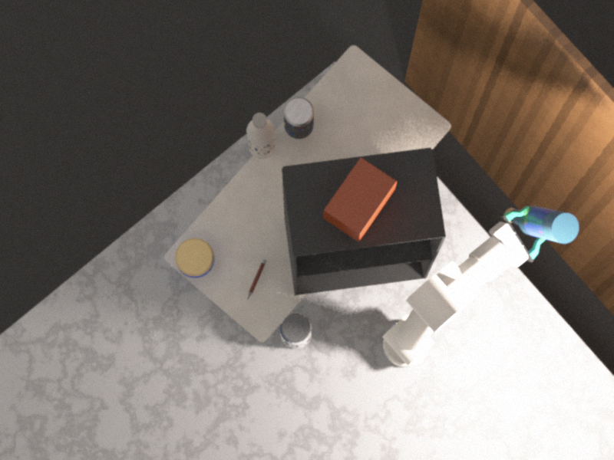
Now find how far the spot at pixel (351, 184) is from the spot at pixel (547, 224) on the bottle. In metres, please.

about 0.42 m

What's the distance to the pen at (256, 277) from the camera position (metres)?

about 3.53 m

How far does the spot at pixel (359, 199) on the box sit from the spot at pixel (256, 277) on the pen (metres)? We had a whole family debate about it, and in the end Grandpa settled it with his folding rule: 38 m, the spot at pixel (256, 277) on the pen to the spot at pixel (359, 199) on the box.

That 38 m doesn't fit this picture. I'd estimate 0.6 m.

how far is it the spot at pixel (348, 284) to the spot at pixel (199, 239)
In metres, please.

about 0.34 m

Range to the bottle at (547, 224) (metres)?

about 3.14 m

